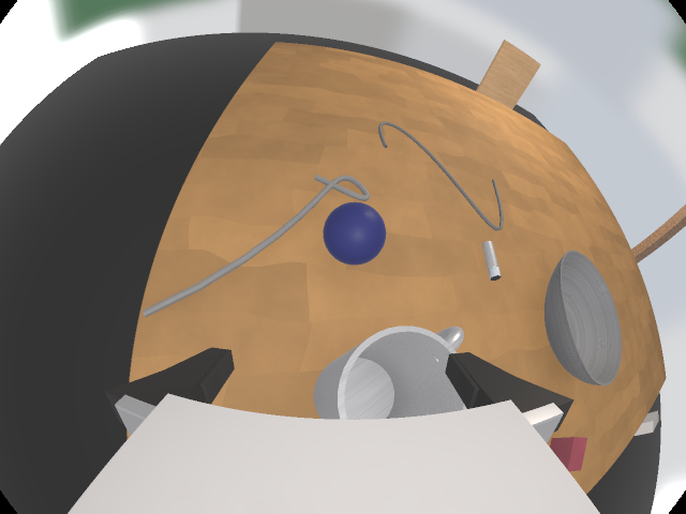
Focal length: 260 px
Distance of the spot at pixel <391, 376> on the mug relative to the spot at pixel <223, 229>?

roughly 20.6 cm

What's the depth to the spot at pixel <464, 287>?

roughly 26.4 cm

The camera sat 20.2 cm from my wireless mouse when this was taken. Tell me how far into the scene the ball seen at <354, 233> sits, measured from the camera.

roughly 20.3 cm

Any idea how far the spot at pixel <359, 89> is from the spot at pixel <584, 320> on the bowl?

roughly 59.8 cm

